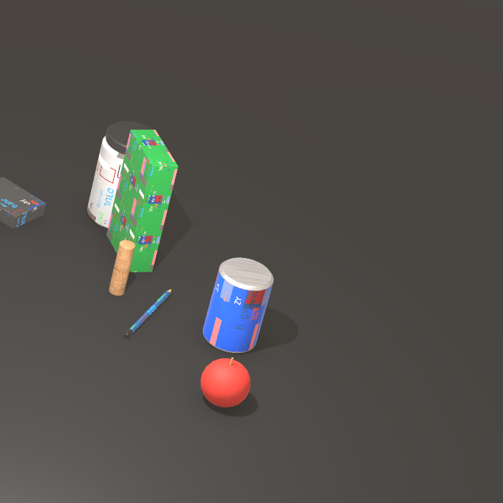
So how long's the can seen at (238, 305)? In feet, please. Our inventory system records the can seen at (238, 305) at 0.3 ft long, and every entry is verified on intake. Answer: 0.3
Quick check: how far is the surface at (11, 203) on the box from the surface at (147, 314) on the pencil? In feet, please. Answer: 0.7
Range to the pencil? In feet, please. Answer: 7.1
